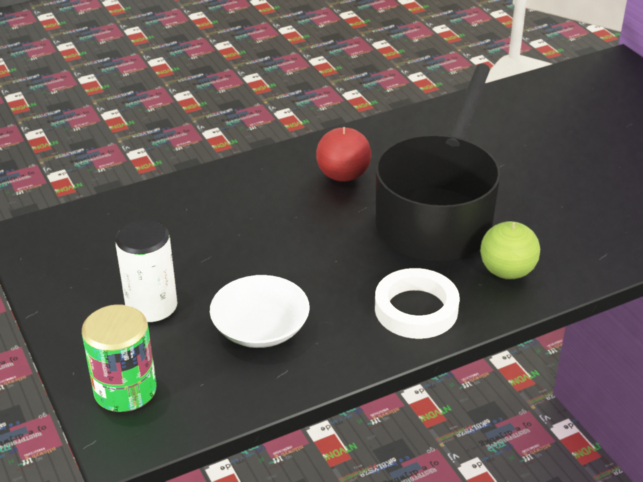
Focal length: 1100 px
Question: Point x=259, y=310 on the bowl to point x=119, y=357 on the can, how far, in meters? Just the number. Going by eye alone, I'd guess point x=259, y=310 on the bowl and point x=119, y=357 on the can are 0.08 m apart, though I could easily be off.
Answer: 0.24

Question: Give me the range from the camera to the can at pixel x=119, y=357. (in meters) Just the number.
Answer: 1.24

